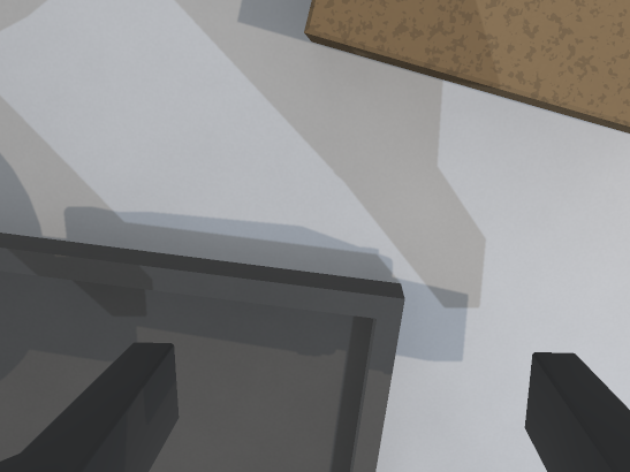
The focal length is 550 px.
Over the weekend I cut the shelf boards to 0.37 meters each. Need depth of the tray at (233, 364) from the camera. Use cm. 14.2 cm
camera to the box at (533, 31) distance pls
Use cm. 9.9 cm
